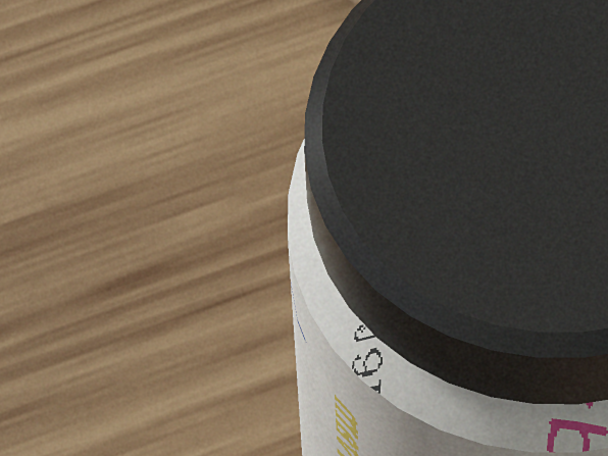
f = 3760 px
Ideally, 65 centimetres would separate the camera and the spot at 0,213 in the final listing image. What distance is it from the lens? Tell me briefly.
55.6 centimetres.
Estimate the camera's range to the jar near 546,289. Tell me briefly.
39.8 centimetres or so.
